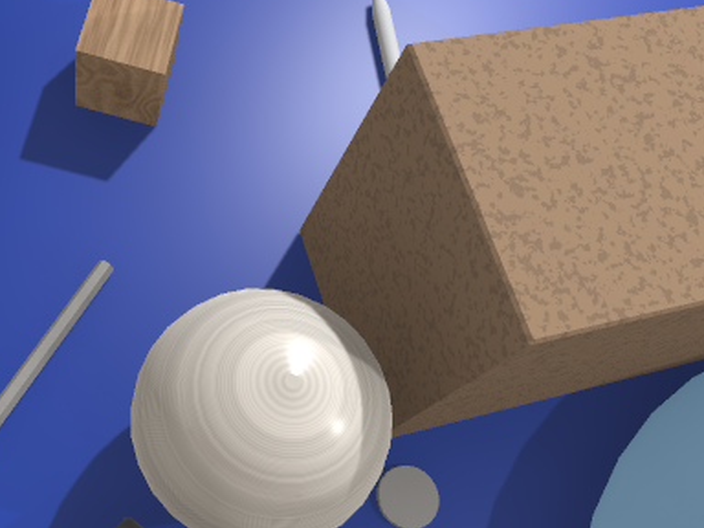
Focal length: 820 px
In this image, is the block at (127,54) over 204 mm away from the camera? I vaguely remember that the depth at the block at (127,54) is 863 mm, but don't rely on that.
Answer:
Yes
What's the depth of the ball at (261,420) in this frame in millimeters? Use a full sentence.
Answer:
Measured from the camera, the ball at (261,420) is 176 mm away.
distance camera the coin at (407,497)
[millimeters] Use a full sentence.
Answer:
Relative to the camera, the coin at (407,497) sits at a depth of 246 mm.
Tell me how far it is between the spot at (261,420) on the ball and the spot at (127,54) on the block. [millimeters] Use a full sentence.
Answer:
Measured point to point, the spot at (261,420) on the ball and the spot at (127,54) on the block are 132 mm apart.
